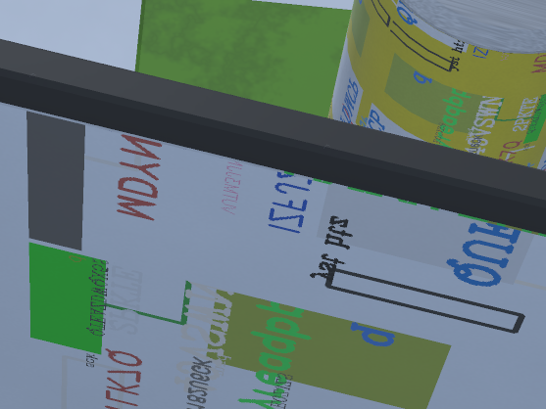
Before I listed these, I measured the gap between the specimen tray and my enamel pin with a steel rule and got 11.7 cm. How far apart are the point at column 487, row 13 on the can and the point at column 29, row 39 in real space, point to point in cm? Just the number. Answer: 159.5
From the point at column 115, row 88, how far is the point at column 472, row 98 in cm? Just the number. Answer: 18.7
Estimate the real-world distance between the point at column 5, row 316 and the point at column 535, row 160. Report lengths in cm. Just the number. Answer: 18.9
